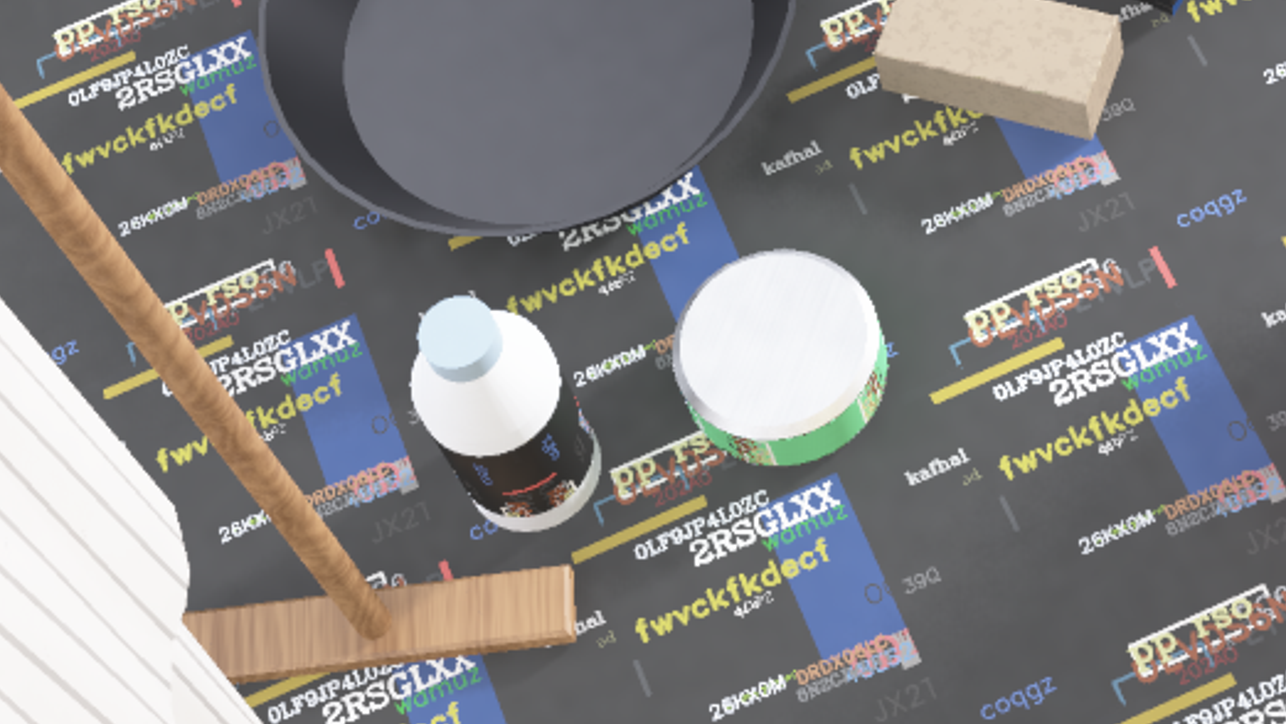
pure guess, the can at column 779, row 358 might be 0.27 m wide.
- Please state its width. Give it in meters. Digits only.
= 0.08
